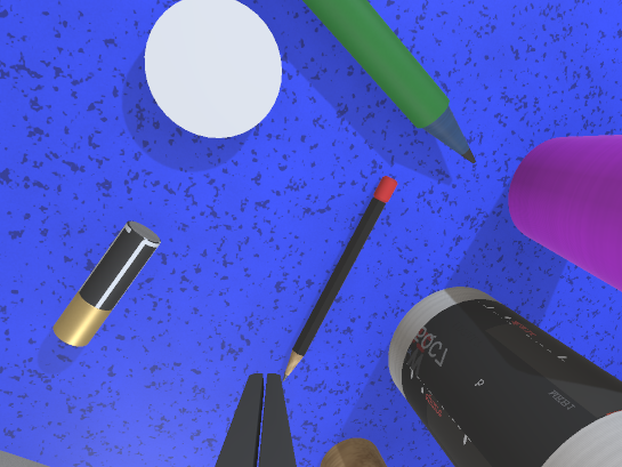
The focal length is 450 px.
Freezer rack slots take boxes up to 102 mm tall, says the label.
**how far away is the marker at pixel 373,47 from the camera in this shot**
162 mm

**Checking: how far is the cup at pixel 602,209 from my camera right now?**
159 mm

